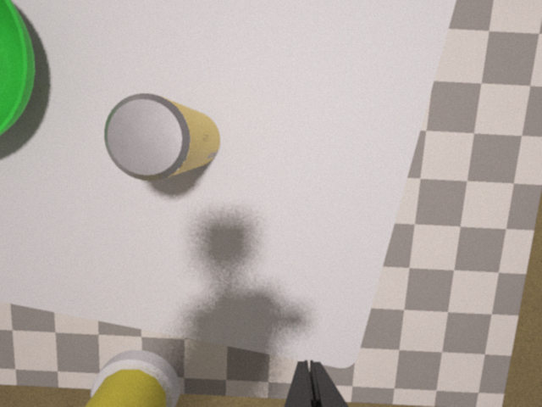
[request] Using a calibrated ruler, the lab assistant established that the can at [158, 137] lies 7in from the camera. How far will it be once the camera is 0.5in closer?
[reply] 6.5in
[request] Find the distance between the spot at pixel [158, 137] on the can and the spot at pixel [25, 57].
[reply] 5.4in
